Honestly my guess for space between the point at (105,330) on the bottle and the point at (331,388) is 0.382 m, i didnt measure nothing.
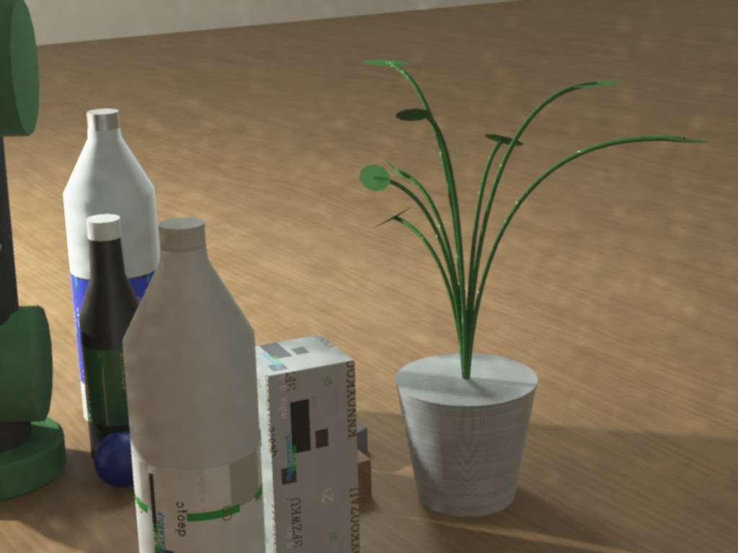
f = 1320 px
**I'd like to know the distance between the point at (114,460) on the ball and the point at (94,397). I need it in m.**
0.081 m

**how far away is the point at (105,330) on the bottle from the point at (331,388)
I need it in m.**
0.319 m

